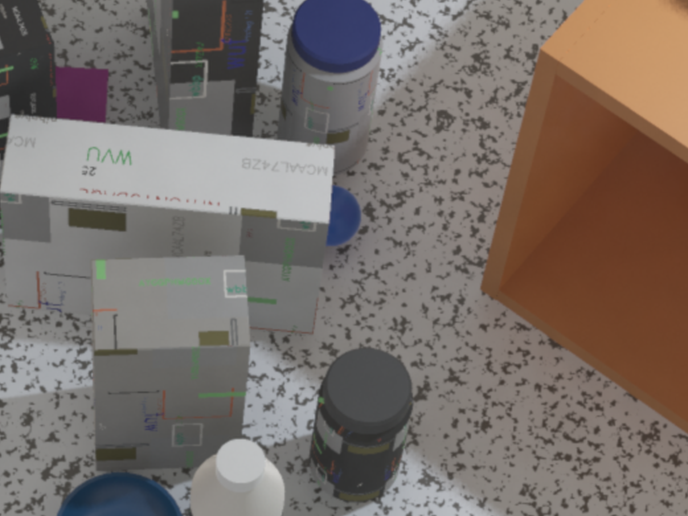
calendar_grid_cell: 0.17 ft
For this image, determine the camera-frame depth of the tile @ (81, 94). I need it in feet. Its depth is about 6 ft.
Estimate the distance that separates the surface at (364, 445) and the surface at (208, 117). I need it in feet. 1 ft or so.
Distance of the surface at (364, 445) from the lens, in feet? Looks like 5 ft.
